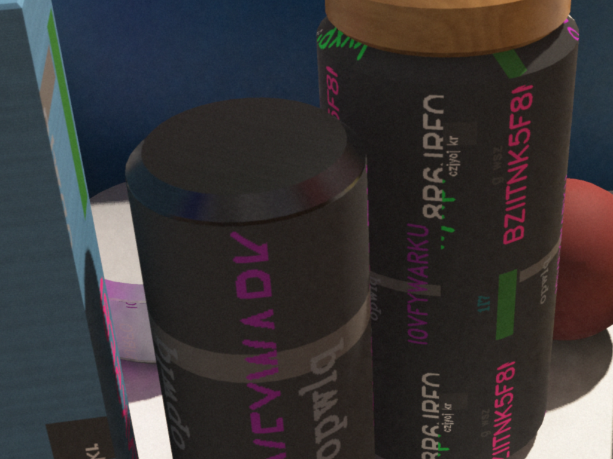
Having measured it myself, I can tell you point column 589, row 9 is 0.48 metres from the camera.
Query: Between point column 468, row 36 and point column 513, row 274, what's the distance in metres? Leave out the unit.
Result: 0.082
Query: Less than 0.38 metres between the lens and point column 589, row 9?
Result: no
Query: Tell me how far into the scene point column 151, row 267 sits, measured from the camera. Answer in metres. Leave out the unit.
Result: 0.266
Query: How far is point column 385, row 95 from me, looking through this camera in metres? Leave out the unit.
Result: 0.298
